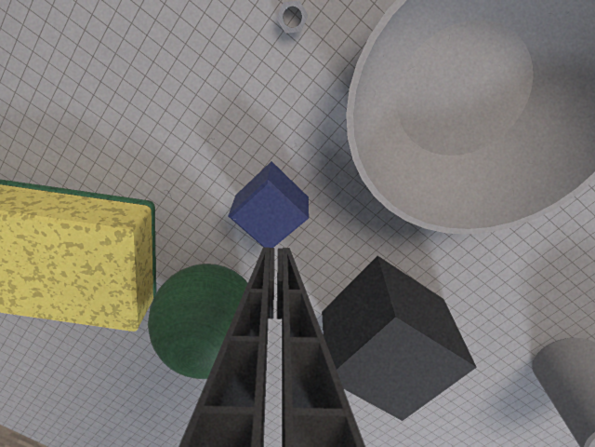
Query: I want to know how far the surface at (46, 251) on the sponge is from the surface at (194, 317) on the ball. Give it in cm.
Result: 9
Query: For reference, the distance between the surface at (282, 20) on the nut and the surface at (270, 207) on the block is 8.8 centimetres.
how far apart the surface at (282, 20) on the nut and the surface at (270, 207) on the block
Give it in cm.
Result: 8.8
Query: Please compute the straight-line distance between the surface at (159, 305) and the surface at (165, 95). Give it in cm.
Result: 11.3
